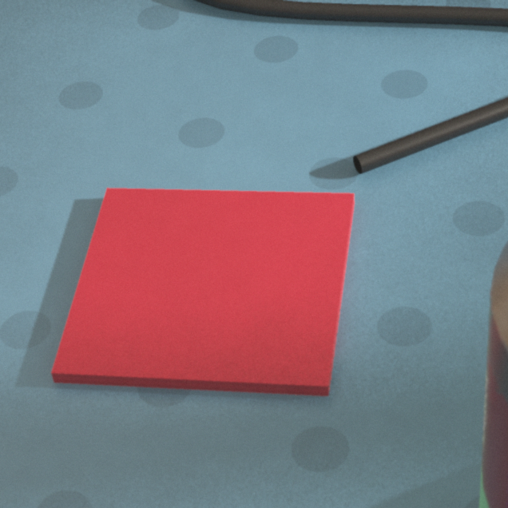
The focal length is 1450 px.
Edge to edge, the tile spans 3.2 inches.
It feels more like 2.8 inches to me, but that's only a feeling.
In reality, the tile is 3.2 inches wide.
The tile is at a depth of 17.3 inches.
